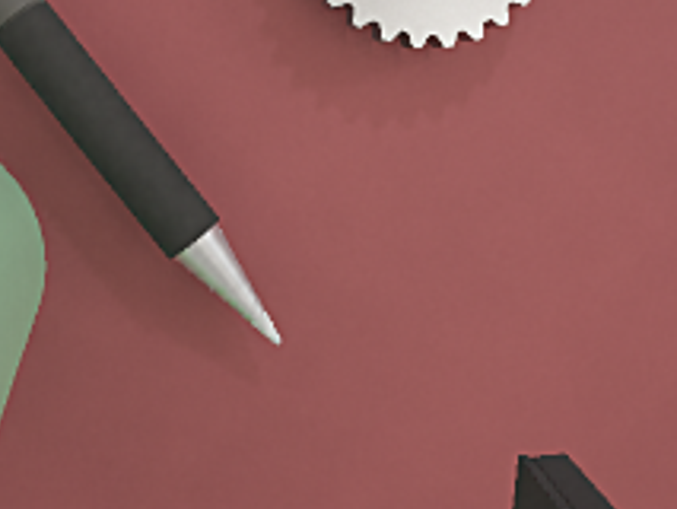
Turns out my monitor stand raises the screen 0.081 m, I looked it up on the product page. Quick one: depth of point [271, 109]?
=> The camera sees point [271, 109] at a depth of 0.191 m.
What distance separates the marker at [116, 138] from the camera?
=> The marker at [116, 138] sits 0.175 m from the camera.
